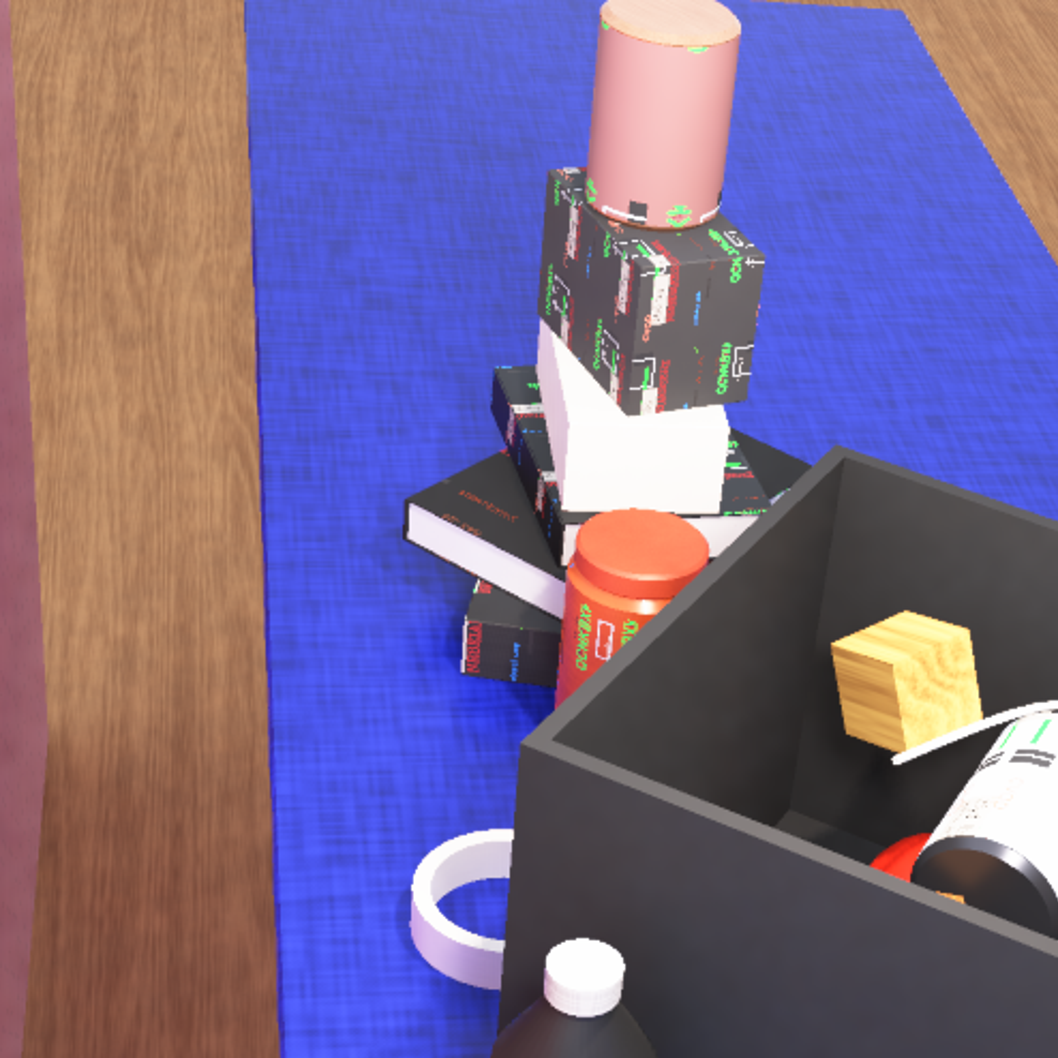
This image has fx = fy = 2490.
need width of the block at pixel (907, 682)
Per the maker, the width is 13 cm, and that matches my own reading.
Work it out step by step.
True size = 13.0 cm (from the question)
Answer: 13.0 cm
